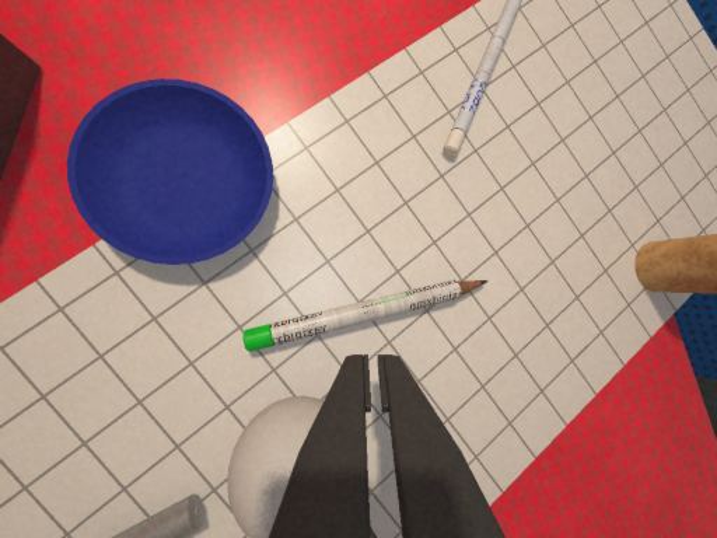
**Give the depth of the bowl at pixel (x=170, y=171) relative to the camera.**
14 cm.

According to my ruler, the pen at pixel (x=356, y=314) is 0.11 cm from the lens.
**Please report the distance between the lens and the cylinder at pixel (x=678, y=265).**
17 cm.

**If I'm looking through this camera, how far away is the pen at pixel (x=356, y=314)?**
It looks closer to 15 cm, so I'd double-check that 0.11 cm.

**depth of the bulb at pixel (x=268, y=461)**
10 cm.

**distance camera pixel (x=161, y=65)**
15 cm.

